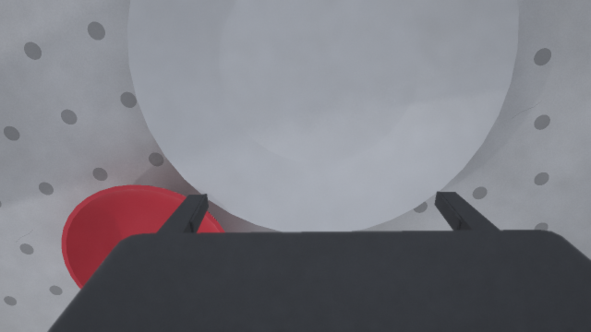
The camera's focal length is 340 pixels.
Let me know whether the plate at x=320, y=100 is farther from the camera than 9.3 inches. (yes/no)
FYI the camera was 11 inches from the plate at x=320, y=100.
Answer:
Yes
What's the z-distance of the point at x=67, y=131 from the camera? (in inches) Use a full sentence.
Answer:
The camera sees the point at x=67, y=131 at a depth of 11.6 inches.
